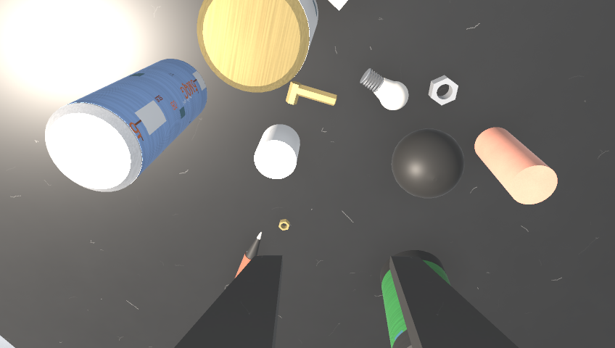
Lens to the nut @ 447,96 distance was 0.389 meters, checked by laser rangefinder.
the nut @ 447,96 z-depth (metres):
0.389
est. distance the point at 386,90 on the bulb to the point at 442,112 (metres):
0.075
